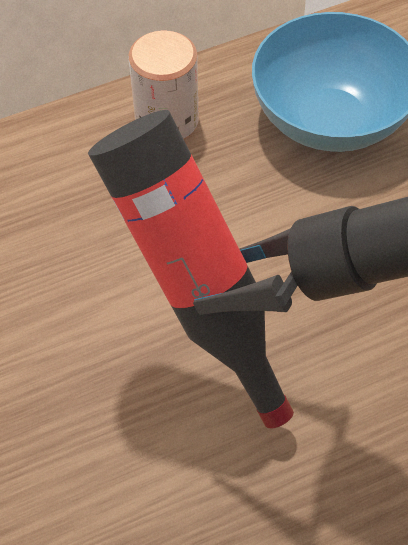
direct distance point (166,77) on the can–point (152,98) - 35 mm
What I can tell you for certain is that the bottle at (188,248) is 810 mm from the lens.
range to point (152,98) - 1066 mm
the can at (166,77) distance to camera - 1039 mm
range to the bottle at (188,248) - 810 mm
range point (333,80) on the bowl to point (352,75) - 23 mm
